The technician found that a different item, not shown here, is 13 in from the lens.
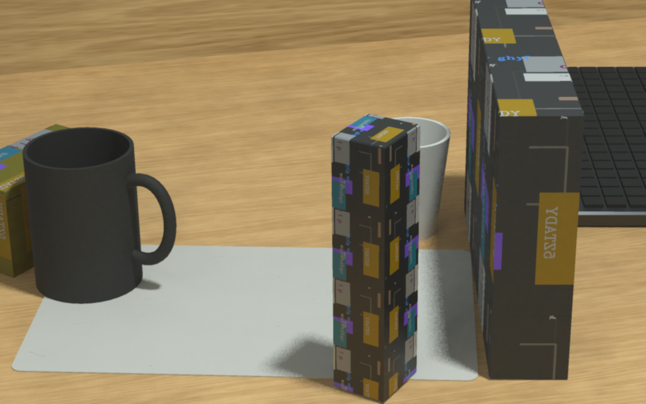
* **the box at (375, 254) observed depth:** 38.9 in
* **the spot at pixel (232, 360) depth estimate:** 42.6 in
